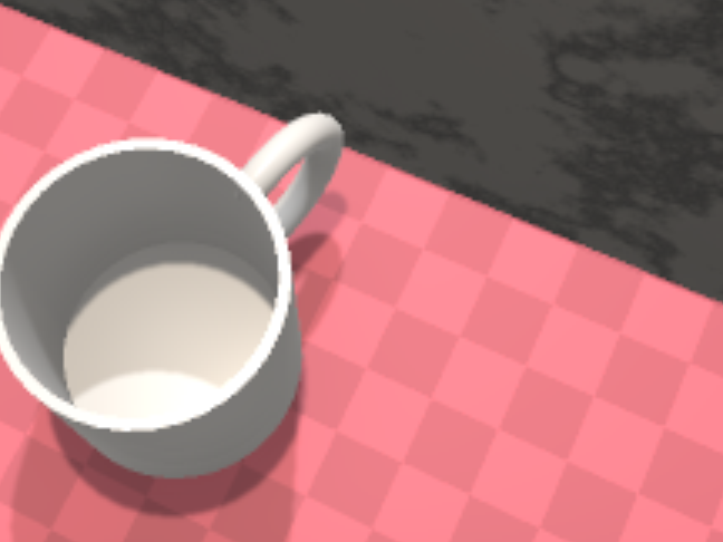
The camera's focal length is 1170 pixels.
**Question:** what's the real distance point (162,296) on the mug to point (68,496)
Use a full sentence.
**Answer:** A straight line from point (162,296) on the mug to point (68,496) would be 0.067 m long.

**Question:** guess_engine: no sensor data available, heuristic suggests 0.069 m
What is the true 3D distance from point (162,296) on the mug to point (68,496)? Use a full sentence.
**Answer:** Going straight from point (162,296) on the mug to point (68,496) covers 0.067 m.

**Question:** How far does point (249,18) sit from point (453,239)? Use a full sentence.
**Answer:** In the real scene, point (453,239) and point (249,18) are separated by 0.312 m, point to point.

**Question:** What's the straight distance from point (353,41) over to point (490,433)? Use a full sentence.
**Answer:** The 3D distance between point (353,41) and point (490,433) comes to 0.315 m.

